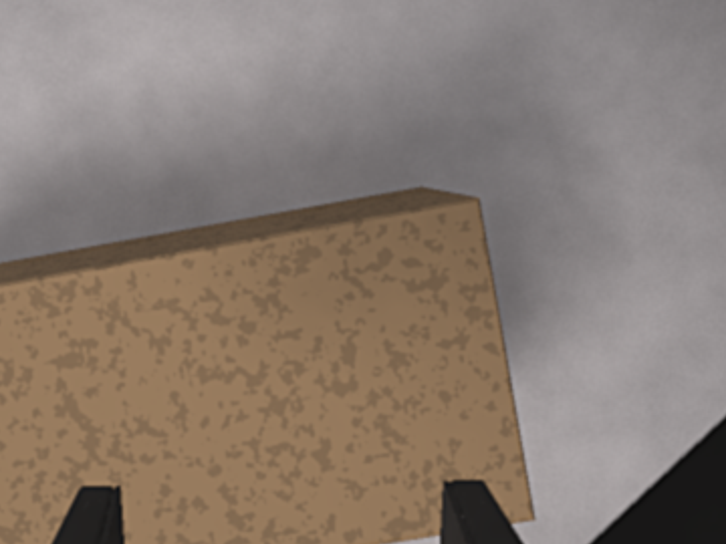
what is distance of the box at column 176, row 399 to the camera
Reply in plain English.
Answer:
The range from the camera to the box at column 176, row 399 is 20.6 centimeters.
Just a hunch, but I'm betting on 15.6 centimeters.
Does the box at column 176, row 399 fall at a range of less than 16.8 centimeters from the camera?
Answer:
no
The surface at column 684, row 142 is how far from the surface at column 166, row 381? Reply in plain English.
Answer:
A straight line from the surface at column 166, row 381 to the surface at column 684, row 142 would be 19.8 centimeters long.
